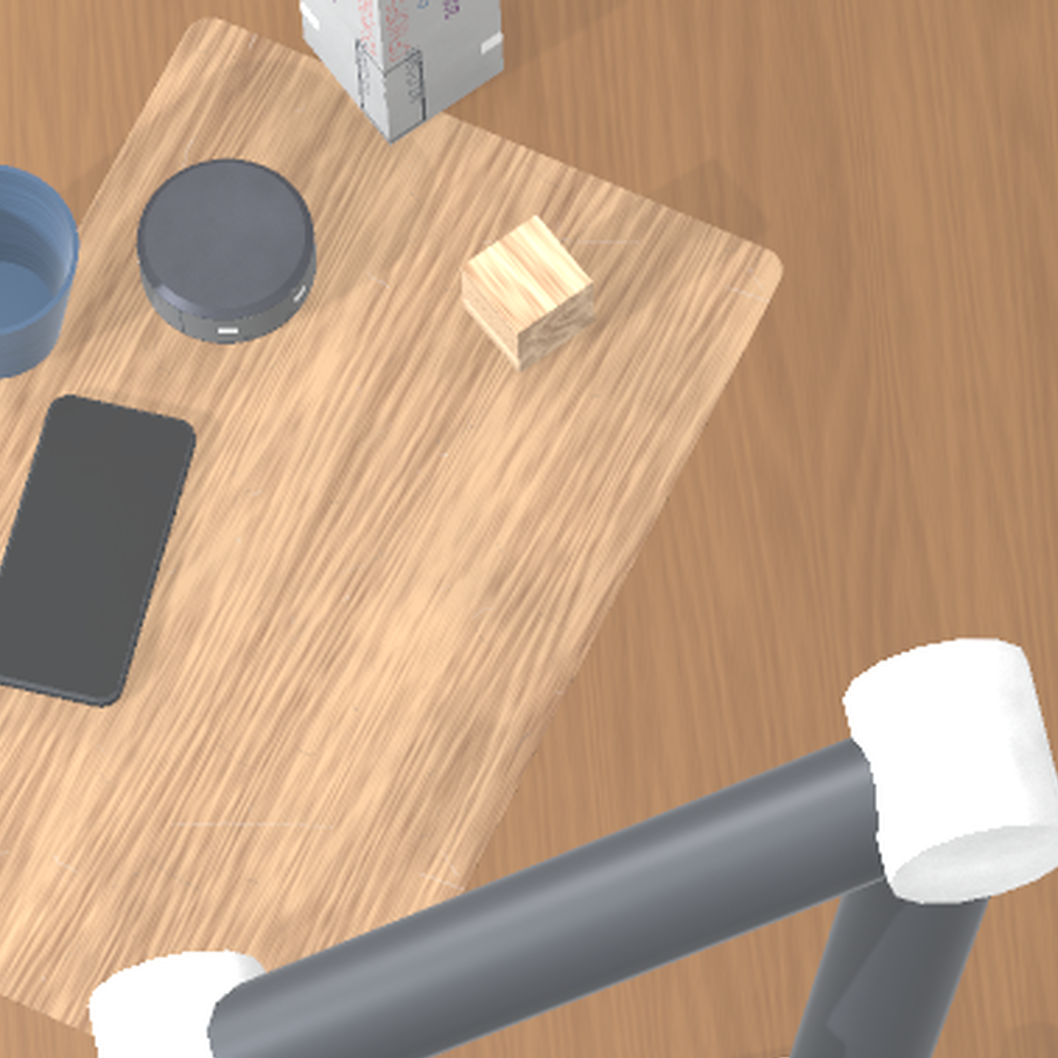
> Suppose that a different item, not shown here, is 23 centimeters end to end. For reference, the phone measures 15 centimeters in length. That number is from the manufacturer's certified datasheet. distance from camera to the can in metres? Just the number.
4.19
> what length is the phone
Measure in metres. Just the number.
0.15
